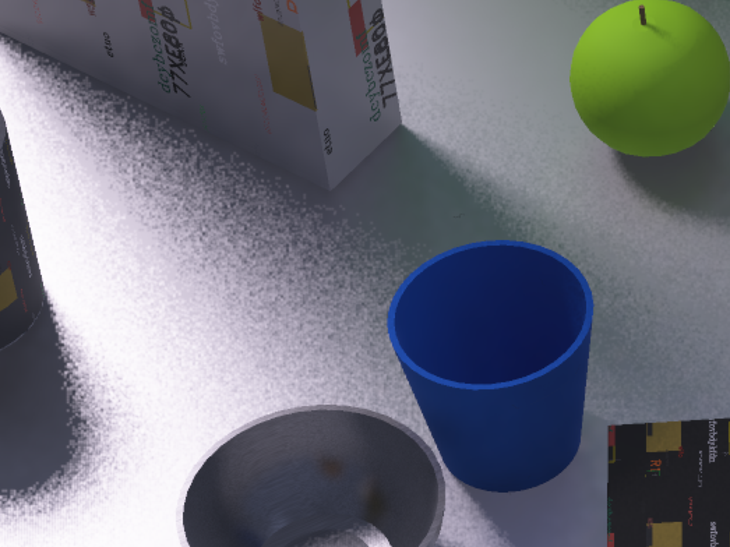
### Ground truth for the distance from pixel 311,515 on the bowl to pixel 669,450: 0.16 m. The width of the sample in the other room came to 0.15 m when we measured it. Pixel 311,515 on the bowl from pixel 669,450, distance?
0.16 m

